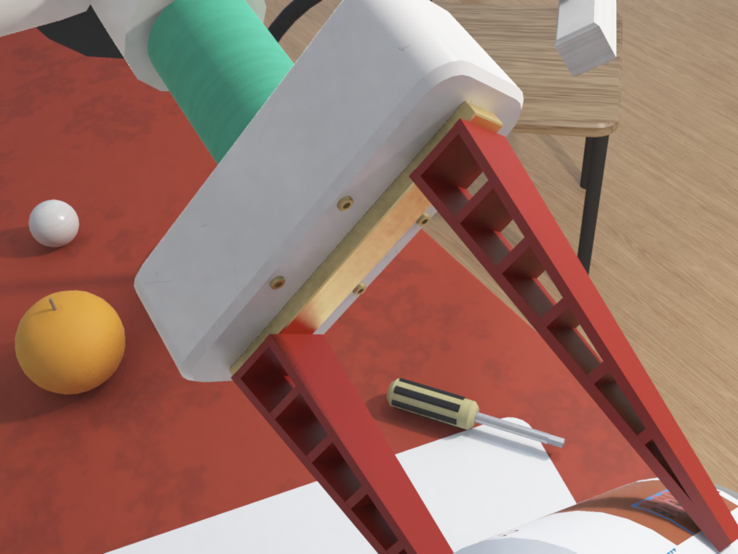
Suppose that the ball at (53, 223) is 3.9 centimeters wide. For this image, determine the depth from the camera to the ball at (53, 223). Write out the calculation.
Physical size ≈ 3.9 cm (as stated)
Edge pixels: (29, 223), (78, 223)
Apparent size = 78 - 29 = 49 px
Focal length ≈ 870 px
Distance = focal length · physical size / apparent size = 870 · 3.9 / 49 = 69.2 cm
